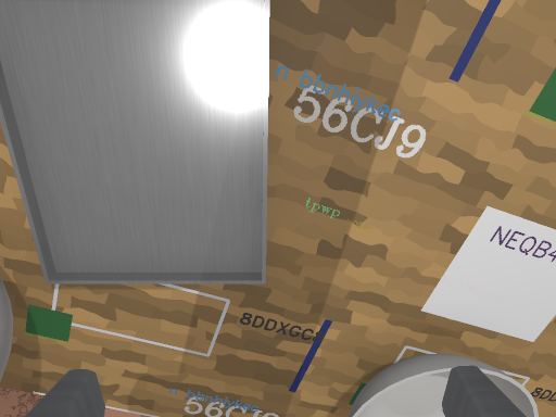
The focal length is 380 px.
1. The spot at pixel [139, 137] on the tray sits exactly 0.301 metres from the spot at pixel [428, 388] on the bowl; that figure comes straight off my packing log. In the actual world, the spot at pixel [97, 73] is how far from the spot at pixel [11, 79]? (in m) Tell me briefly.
Straight line: 0.047 metres.
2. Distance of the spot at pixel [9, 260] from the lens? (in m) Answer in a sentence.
It's 0.259 metres away.
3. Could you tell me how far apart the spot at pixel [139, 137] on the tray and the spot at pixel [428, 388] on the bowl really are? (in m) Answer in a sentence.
It comes to 0.301 metres.
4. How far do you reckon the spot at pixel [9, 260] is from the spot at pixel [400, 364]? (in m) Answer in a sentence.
I get 0.286 metres.
